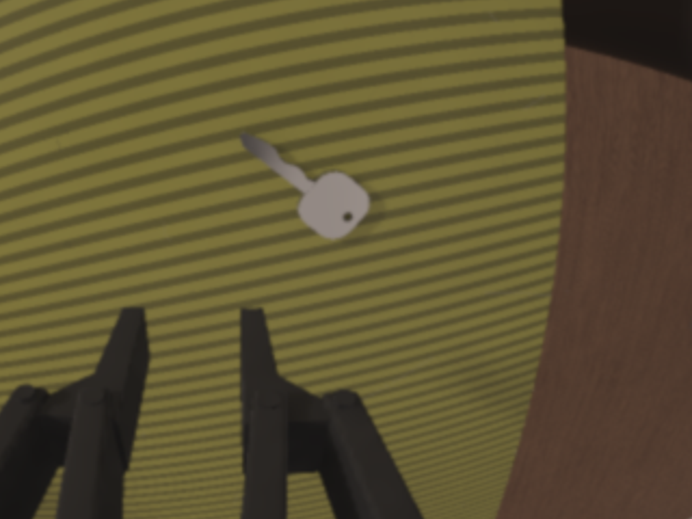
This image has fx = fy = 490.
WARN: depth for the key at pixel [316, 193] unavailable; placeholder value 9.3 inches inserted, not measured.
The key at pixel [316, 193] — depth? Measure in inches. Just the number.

6.9

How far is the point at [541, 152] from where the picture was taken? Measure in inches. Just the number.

7.6

